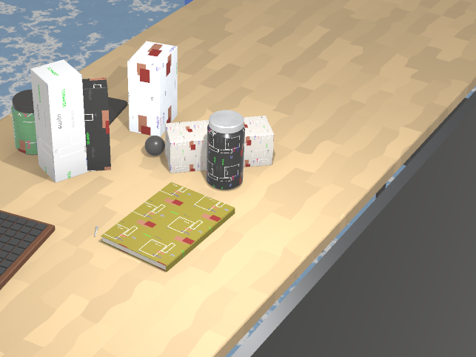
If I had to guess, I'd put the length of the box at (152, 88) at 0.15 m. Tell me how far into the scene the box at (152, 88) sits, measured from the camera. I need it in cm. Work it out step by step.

Real span ~ 18.4 cm
Edges: (152, 42), (152, 135)
Span in pixels = 135 - 42 = 93 px
Focal length ~ 1020 px
Depth = focal length * real span / span in pixels = 1020 * 18.4 / 93 = 201.8 cm
